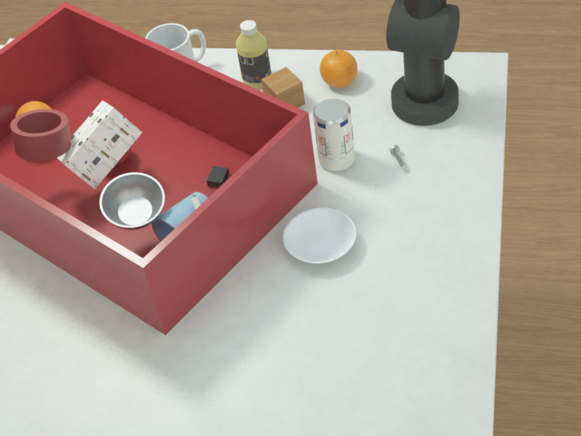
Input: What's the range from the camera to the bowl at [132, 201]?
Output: ~182 centimetres.
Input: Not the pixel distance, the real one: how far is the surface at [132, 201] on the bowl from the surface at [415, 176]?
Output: ~50 centimetres.
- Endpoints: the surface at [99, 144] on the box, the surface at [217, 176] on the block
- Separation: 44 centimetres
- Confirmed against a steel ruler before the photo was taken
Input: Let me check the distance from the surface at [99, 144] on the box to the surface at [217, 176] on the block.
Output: 44 centimetres.
